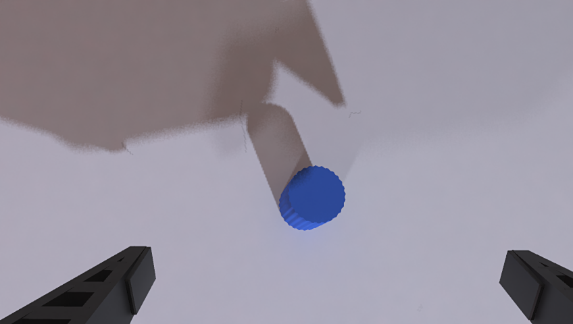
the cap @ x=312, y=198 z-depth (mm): 131
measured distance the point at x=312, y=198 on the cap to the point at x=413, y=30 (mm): 118
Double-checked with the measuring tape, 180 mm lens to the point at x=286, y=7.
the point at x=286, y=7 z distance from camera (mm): 180
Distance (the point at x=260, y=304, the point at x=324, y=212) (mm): 45
